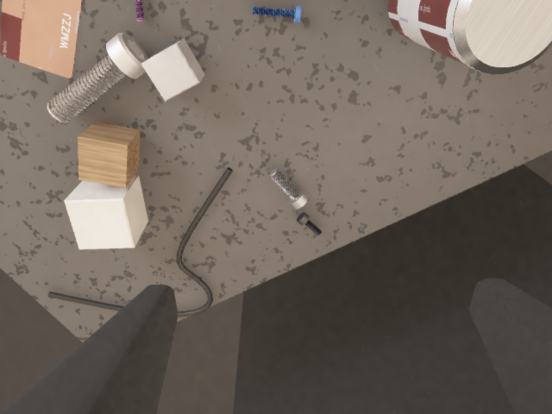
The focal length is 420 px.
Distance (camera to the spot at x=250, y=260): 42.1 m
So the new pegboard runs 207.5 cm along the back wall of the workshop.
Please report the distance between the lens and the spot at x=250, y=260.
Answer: I think there's been a mix-up: it looks like 42.1 cm, not 42.1 m.
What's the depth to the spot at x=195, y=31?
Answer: 31.8 cm
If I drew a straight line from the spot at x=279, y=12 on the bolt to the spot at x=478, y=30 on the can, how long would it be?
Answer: 15.4 cm
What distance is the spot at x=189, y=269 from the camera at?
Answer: 42.5 cm
